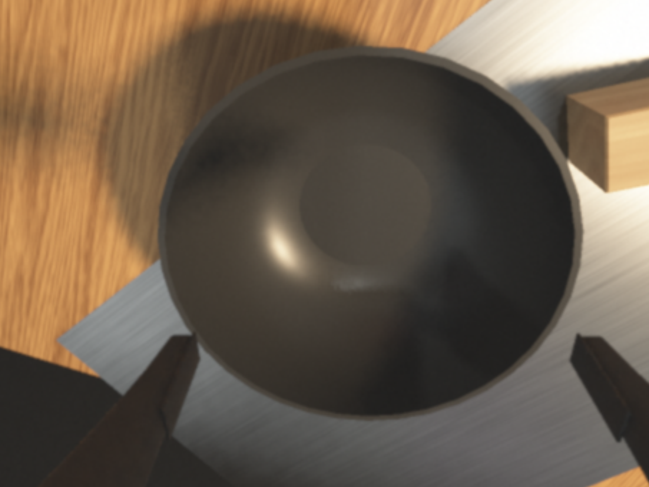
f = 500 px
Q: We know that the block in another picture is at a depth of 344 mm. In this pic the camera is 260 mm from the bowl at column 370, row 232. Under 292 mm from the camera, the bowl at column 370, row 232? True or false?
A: True
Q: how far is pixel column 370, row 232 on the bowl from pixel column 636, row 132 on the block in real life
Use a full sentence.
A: Measured in 3D, the distance from pixel column 636, row 132 on the block to pixel column 370, row 232 on the bowl is 125 mm.
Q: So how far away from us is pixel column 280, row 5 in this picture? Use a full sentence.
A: The z-distance from the camera to pixel column 280, row 5 is 218 mm.
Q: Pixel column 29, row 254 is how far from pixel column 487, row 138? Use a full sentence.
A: The straight-line distance between pixel column 487, row 138 and pixel column 29, row 254 is 256 mm.
